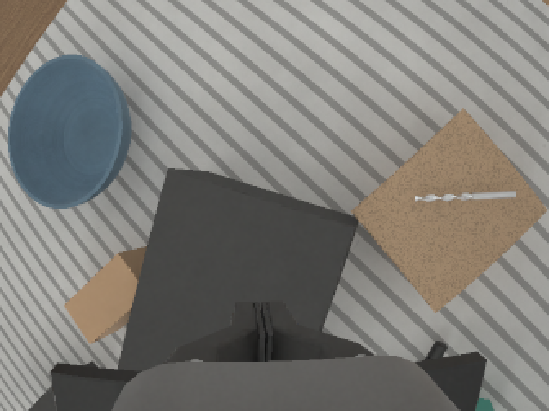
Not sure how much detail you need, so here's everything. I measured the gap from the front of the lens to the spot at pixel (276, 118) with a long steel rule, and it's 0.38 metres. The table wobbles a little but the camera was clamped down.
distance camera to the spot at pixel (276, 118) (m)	0.38
